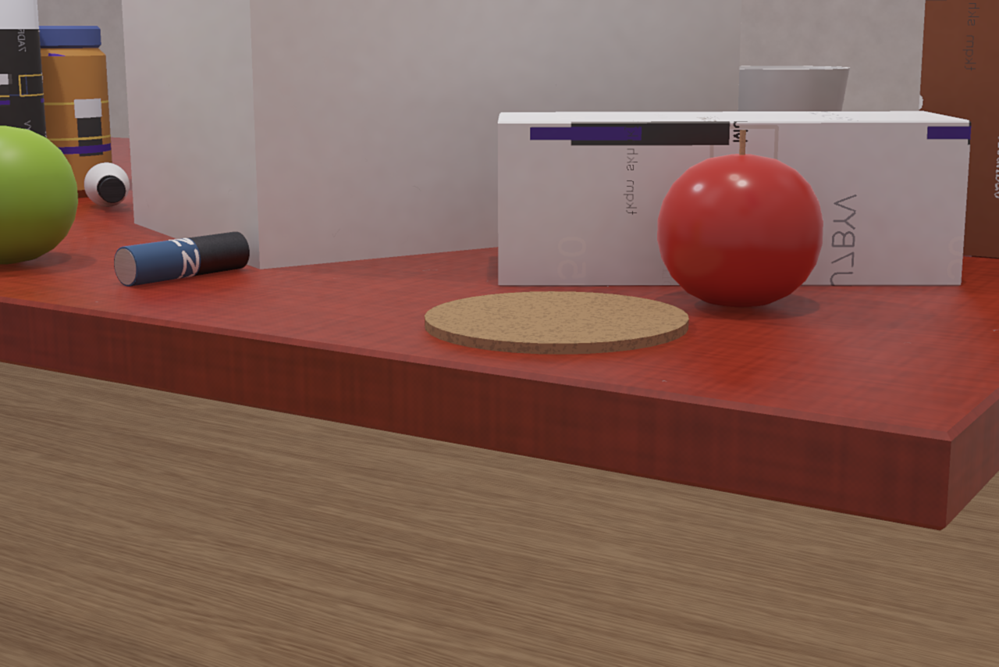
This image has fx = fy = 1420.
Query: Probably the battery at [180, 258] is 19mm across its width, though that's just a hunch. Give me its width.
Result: 18mm
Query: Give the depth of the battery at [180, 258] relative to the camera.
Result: 656mm
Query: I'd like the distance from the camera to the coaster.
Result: 544mm
